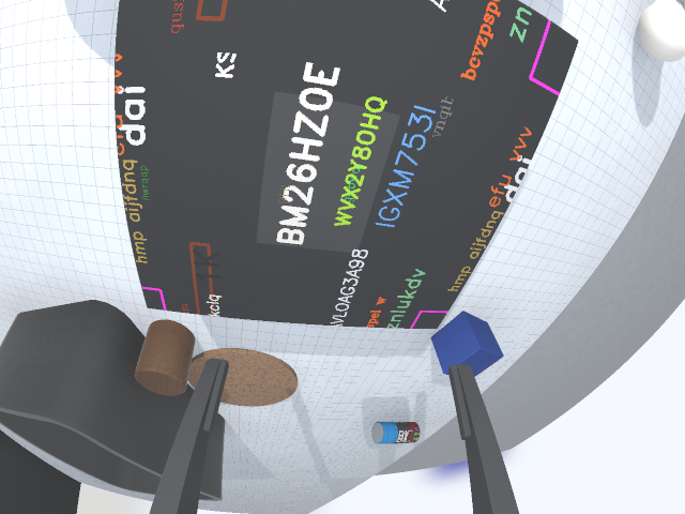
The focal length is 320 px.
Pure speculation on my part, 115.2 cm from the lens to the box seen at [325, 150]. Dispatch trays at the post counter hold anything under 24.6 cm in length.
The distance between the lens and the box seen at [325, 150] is 9 cm.
